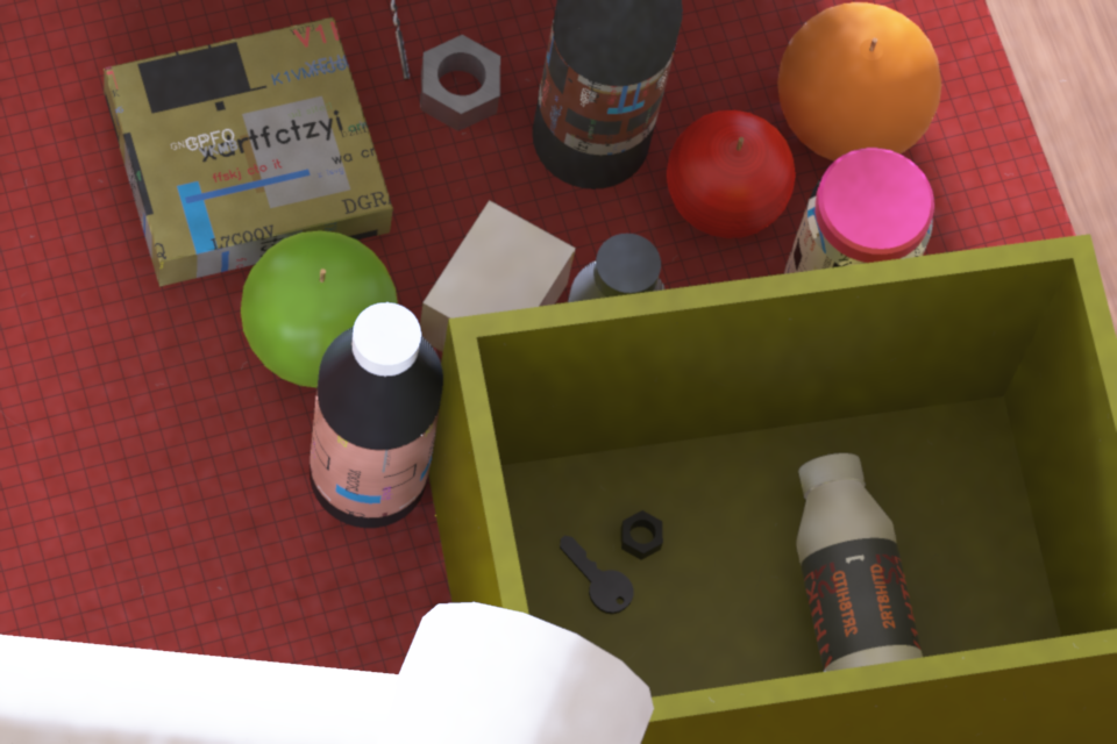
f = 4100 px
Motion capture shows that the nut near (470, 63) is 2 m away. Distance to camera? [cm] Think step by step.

Depth ≈ 200.0 cm (given)
Answer: 200.0 cm
